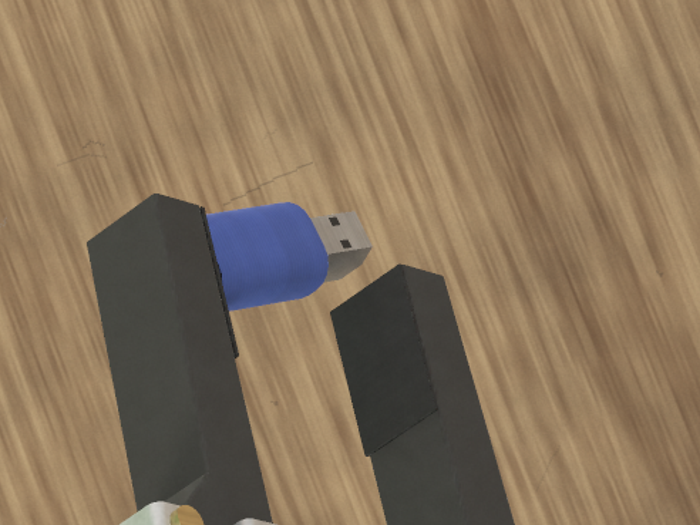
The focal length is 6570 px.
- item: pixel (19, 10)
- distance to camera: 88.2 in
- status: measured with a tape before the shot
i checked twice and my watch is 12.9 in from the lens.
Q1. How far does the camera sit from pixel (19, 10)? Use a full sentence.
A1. In camera coordinates, pixel (19, 10) has a depth of 88.2 in.

